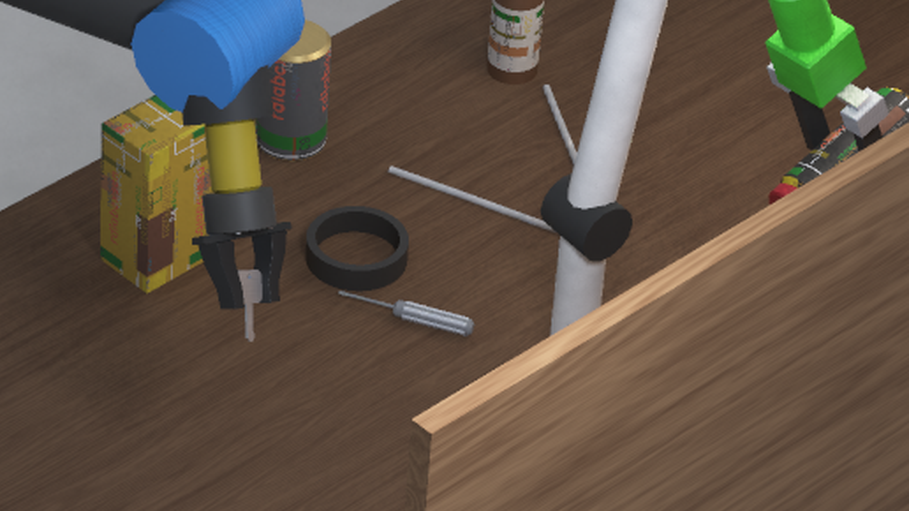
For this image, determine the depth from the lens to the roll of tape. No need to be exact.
370 centimetres
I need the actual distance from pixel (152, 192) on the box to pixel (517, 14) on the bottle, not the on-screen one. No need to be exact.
46 centimetres
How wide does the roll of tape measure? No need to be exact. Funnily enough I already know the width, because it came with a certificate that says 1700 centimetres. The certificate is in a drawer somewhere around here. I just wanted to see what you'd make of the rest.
About 9 centimetres, going by the photo. Is 1700 centimetres a typo?
